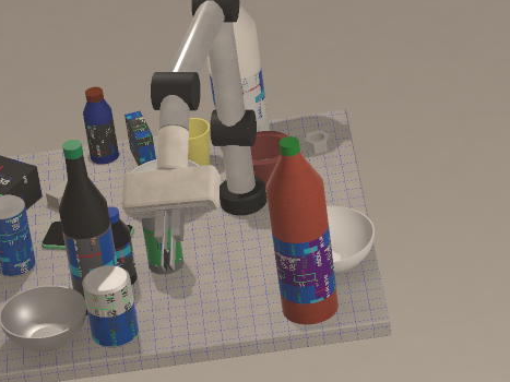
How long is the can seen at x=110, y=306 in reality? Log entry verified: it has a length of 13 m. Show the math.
13 m can't be right, so I'll go by the picture.
Distance from the camera ≈ 449.7 cm
Endpoints: (103, 267), (118, 346)
Span in the image = √((118 - 103)² + (346 - 267)²) = 80 px
Focal length ≈ 2900 px
Real span = distance from the camera × span in the image / focal length = 449.7 × 80 / 2900 = 12.4 cm
